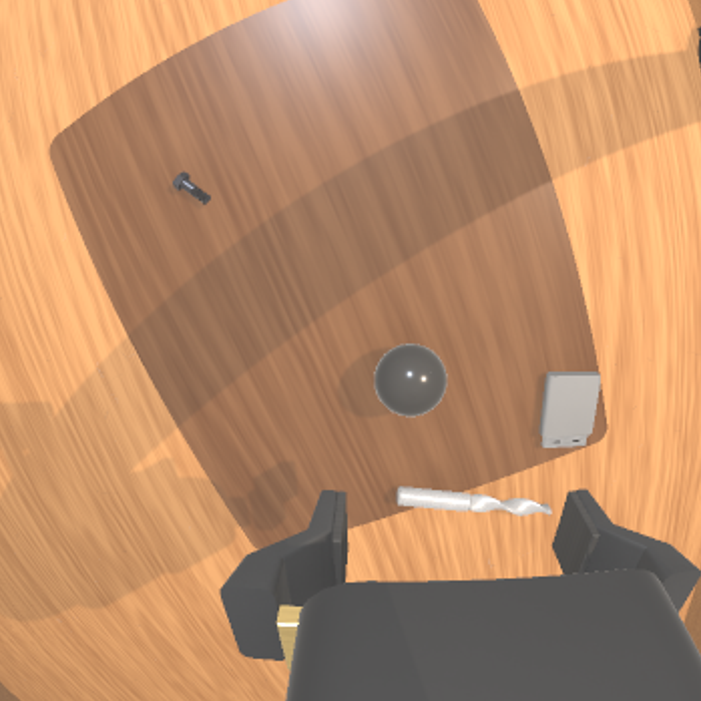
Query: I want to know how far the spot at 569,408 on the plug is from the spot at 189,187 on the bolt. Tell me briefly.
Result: 25.8 cm or so.
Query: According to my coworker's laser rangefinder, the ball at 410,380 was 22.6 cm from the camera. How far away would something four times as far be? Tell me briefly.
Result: That comes to 90.4 cm.
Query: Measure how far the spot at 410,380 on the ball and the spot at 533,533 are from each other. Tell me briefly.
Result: It comes to 17.3 cm.
